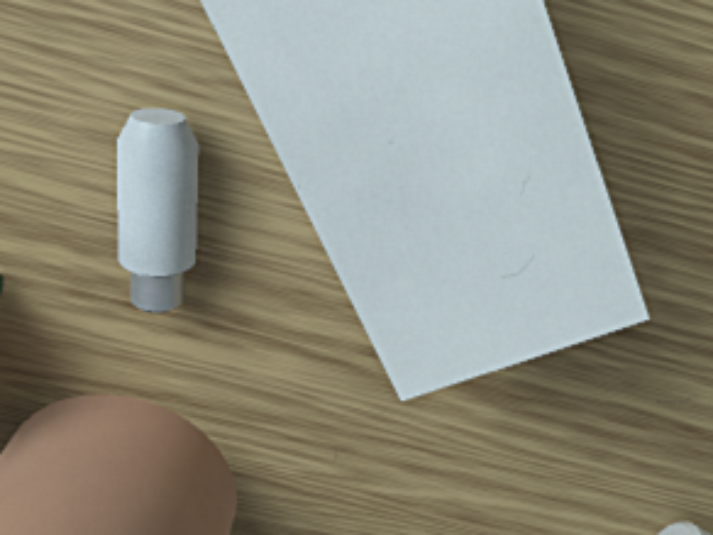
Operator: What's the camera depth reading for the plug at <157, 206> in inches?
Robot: 8.6
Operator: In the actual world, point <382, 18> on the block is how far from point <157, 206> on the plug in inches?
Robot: 3.5
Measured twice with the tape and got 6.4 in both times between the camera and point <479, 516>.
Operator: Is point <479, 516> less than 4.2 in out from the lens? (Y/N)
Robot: N.
